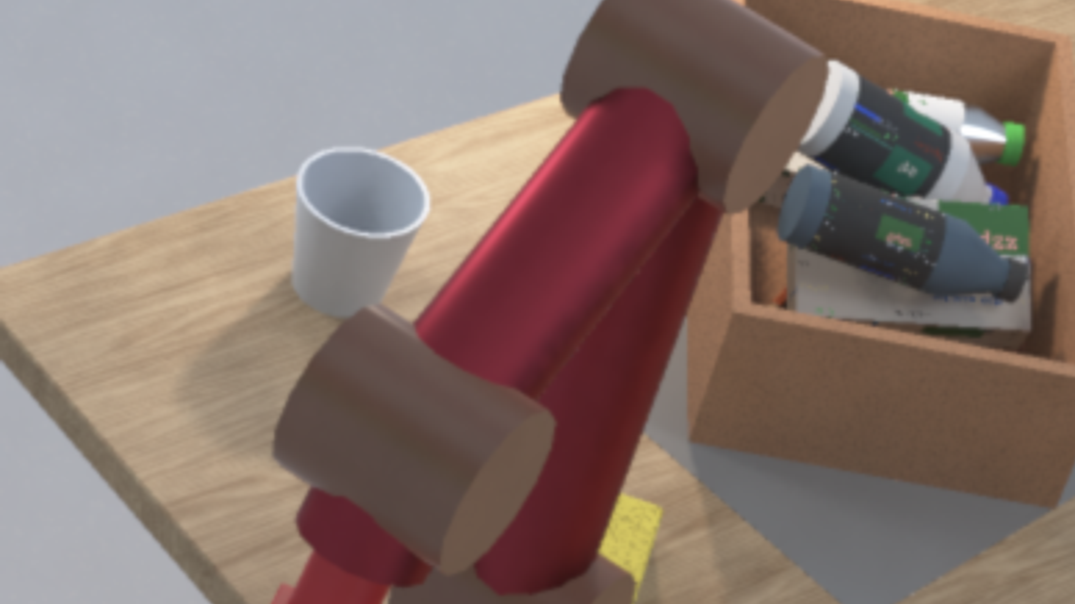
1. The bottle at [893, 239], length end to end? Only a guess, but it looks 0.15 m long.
It's about 0.18 m long.
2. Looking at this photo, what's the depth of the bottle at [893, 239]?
I'd say 3.15 m.
